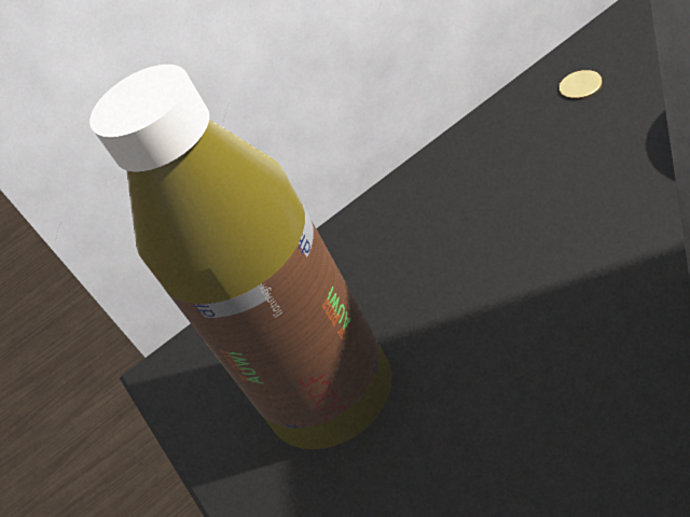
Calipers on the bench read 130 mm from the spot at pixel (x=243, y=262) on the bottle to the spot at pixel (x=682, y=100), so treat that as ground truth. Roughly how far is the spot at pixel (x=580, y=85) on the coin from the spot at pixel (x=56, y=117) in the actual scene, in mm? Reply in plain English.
It comes to 399 mm.

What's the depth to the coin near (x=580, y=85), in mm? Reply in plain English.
407 mm from the camera.

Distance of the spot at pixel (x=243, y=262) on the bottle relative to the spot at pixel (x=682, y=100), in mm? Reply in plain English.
130 mm

